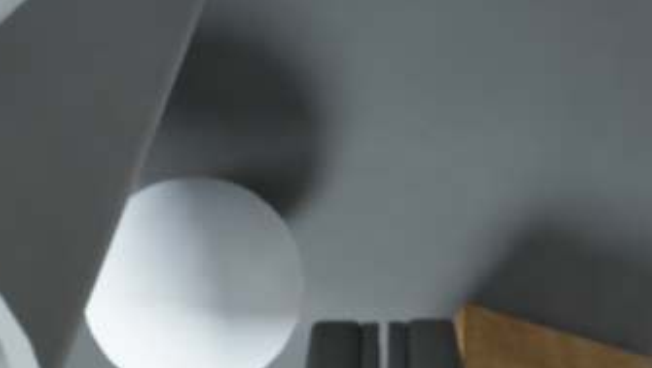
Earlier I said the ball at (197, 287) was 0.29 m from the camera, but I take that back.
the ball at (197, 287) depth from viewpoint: 0.17 m
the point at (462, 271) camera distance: 0.22 m
